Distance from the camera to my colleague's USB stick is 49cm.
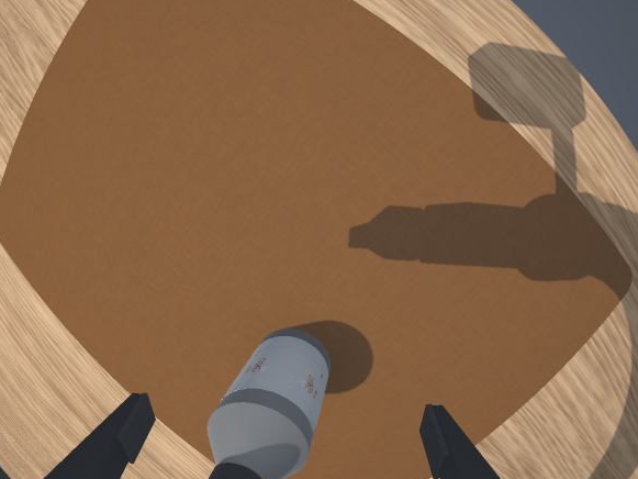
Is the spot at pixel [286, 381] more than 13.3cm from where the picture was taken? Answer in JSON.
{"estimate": true}
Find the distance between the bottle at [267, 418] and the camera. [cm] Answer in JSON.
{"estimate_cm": 17.9}
